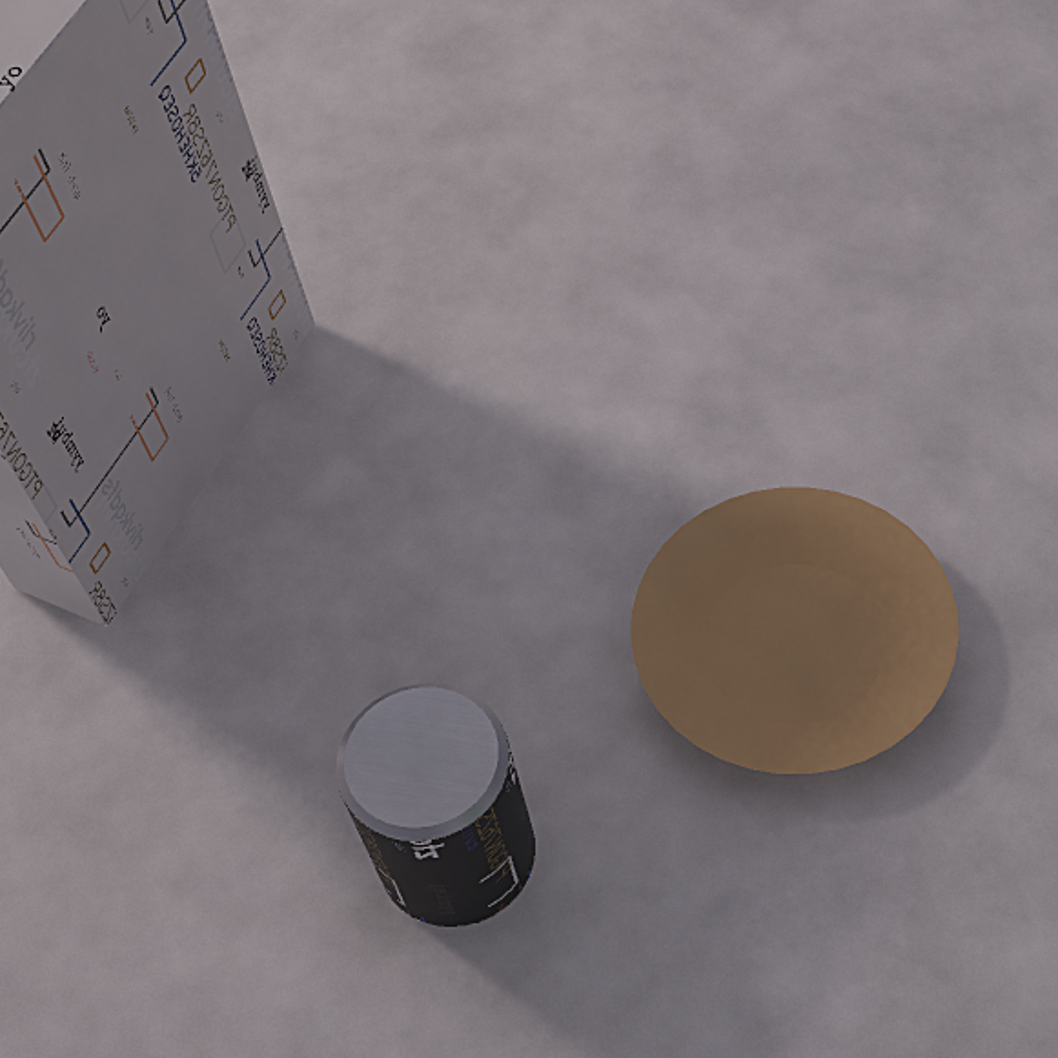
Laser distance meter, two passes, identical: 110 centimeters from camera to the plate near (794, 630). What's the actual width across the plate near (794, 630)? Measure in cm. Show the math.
Distance from the camera: about 110.0 cm (given)
Edges: (630, 630), (956, 630)
Size in the image = 956 - 630 = 326 px
Focal length: about 2080 px
Actual size = distance from the camera * size in the image / focal length = 110.0 * 326 / 2080 = 17.2 cm
